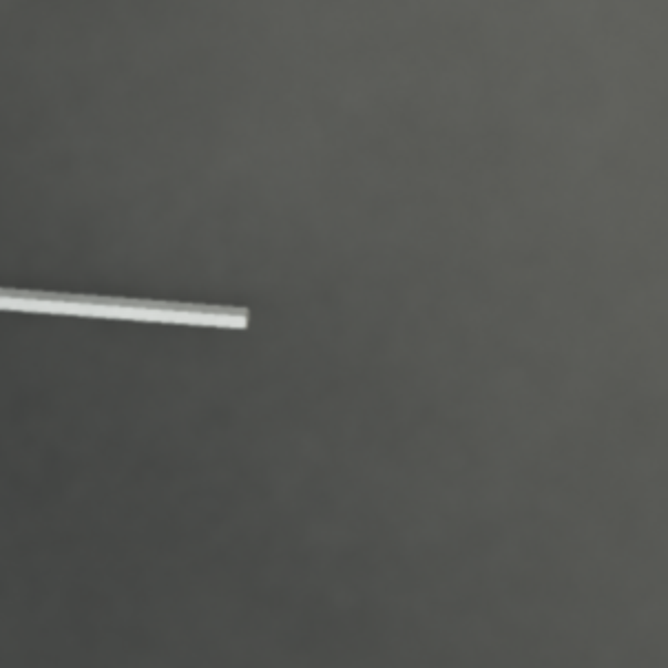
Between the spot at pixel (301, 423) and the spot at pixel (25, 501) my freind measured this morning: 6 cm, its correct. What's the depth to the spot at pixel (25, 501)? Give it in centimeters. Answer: 23.5 cm
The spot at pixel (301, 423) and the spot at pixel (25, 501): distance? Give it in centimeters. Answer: 6 cm
